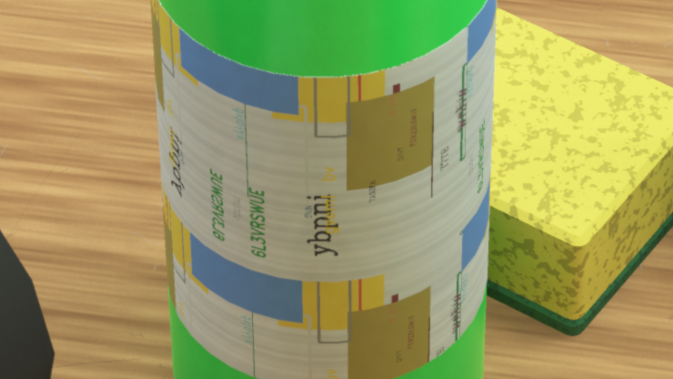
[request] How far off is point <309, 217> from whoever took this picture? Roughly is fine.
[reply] Approx. 35 inches
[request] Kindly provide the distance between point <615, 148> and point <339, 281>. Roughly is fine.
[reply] Approx. 5 inches
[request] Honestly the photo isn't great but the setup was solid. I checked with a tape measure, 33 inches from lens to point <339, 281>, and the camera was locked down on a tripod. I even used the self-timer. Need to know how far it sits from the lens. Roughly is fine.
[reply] 33 inches
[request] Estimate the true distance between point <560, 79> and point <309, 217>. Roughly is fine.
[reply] Approx. 6 inches
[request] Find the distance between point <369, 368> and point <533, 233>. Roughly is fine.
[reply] Approx. 3 inches
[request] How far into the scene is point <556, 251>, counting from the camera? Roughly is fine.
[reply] Approx. 36 inches
